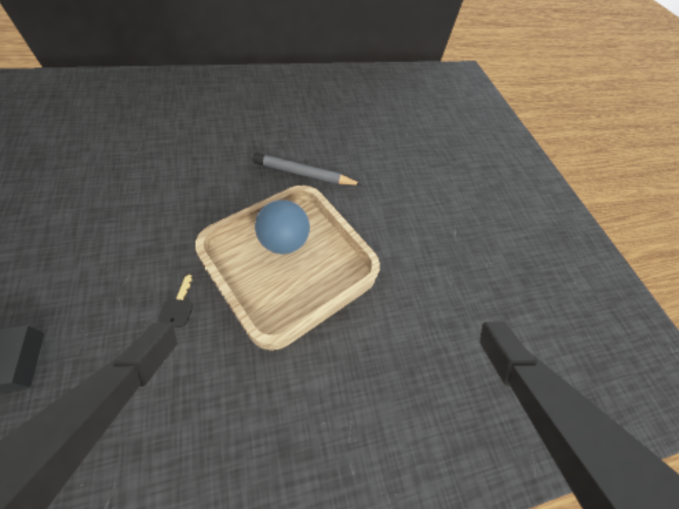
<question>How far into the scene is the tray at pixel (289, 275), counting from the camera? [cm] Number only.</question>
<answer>35.1</answer>
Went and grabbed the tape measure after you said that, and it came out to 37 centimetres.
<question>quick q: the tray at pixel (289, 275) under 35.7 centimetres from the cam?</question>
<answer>nope</answer>
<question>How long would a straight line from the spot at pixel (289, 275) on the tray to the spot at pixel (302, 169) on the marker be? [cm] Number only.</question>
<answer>15.4</answer>
